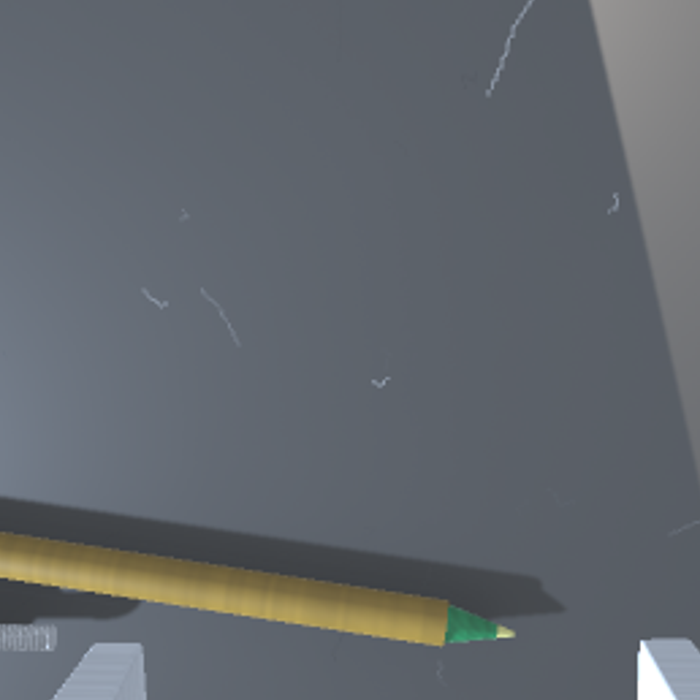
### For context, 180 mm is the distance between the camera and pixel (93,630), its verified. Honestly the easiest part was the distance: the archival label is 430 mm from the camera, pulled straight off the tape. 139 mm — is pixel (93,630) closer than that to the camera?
Nope

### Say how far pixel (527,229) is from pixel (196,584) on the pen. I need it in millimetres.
Approximately 86 mm

